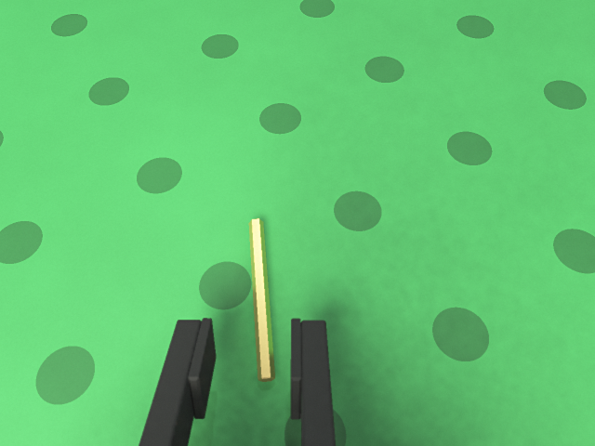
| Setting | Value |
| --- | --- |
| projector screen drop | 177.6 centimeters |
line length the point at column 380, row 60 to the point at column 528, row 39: 6.5 centimeters
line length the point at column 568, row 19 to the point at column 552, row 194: 9.8 centimeters
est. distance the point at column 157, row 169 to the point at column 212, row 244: 3.8 centimeters
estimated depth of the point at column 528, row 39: 20 centimeters
